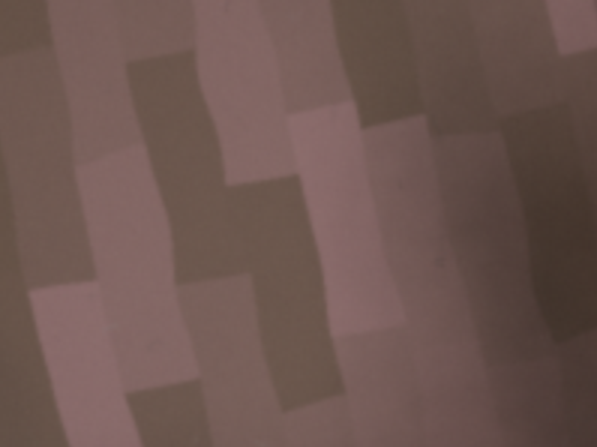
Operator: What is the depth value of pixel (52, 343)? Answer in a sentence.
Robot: The distance between the lens and pixel (52, 343) is 16.9 cm.
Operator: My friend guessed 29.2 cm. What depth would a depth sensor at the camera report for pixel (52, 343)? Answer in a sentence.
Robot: The camera sees pixel (52, 343) at a depth of 16.9 cm.
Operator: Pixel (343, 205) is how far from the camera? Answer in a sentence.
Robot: The camera depth at pixel (343, 205) is 16.6 cm.
